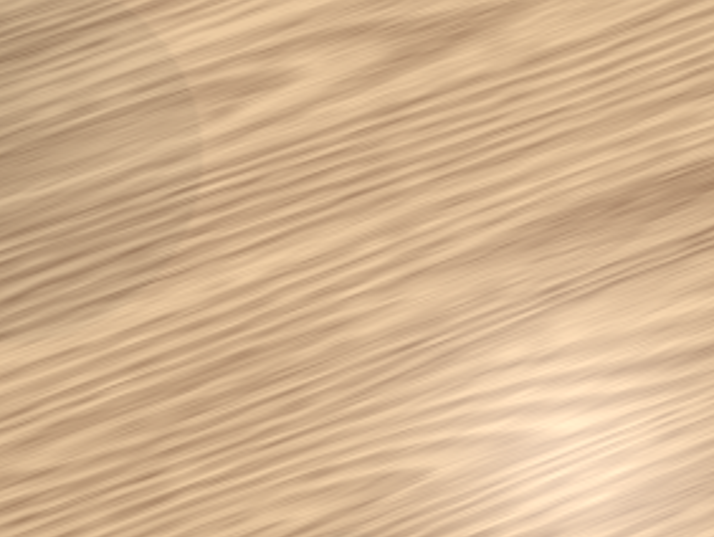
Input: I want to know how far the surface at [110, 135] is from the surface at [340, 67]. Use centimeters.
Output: 6 centimeters.
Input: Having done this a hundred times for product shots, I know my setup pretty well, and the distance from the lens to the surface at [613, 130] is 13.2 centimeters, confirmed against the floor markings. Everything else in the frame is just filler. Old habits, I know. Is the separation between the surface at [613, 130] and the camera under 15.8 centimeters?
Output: Yes.
